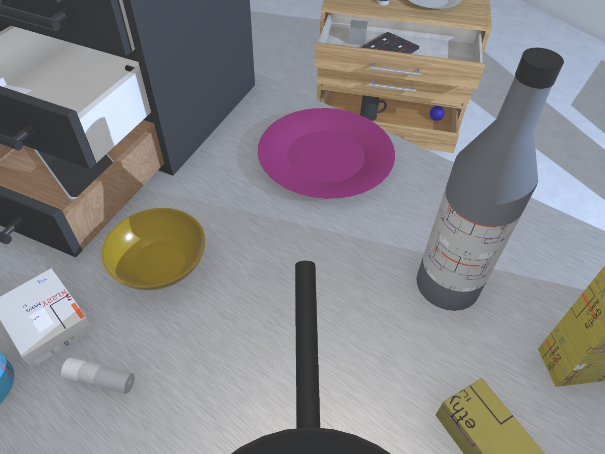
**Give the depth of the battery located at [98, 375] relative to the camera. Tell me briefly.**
About 50 centimeters.

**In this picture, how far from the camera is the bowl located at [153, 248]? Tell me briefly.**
About 62.6 centimeters.

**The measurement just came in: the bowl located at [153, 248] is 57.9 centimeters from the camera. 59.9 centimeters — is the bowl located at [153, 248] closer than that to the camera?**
yes

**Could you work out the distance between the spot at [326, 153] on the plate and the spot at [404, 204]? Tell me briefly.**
Straight line: 13.4 centimeters.

